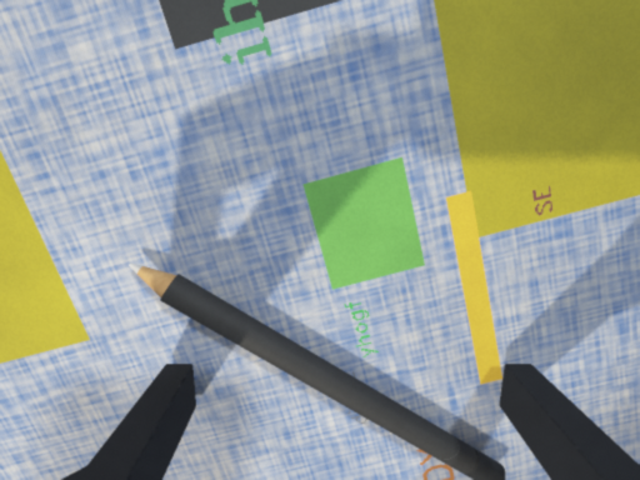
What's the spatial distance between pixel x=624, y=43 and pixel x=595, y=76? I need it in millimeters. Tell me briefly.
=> Roughly 10 mm in a straight line.
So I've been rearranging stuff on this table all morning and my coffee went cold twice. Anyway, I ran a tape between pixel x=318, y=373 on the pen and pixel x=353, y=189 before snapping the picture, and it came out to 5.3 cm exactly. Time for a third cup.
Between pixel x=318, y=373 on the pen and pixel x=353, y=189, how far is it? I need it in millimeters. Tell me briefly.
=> From what you told me, 53 mm.
